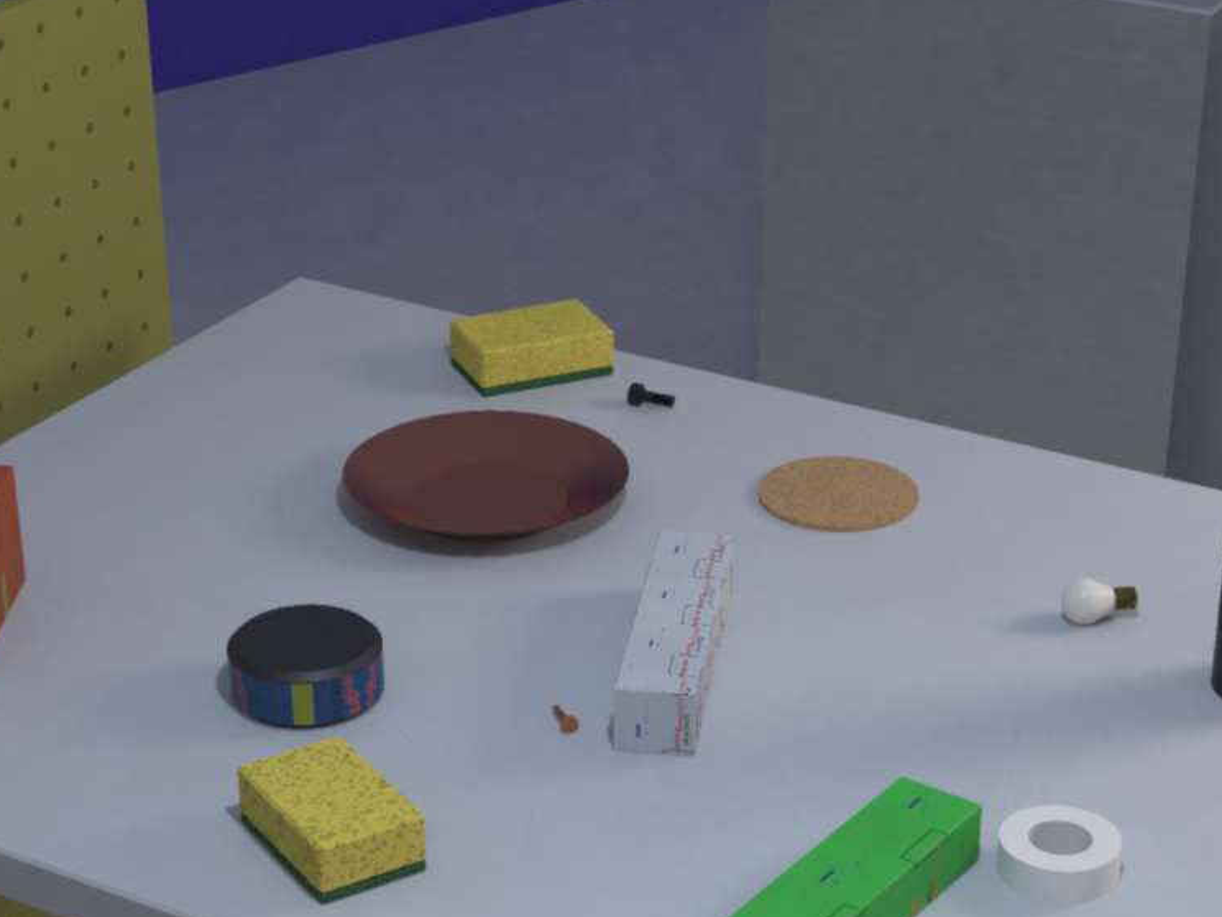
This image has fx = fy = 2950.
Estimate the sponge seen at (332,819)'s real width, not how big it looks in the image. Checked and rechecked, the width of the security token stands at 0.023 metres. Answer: 0.07 metres
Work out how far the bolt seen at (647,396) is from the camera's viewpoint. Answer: 1.95 metres
